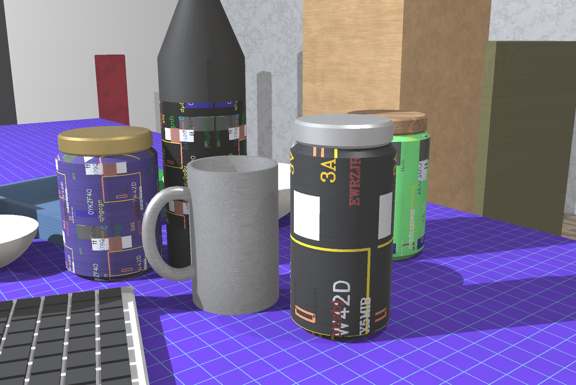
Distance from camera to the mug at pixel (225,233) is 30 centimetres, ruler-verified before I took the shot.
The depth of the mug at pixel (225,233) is 30 centimetres.
